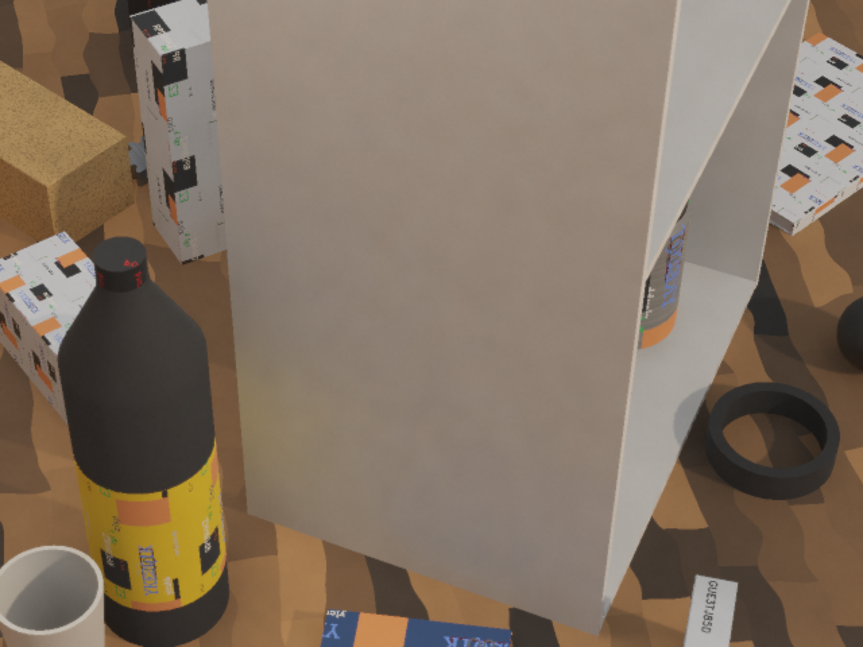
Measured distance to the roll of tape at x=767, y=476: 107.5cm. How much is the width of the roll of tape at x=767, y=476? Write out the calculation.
Depth = 107.5 cm (your figure)
Opposite edges: (708, 424), (834, 456)
Size in the image = sqrt((834 - 708)**2 + (456 - 424)**2) = 130 px
Focal length ~ 1920 px
True size = depth * size in the image / focal length = 107.5 * 130 / 1920 = 7.3 cm
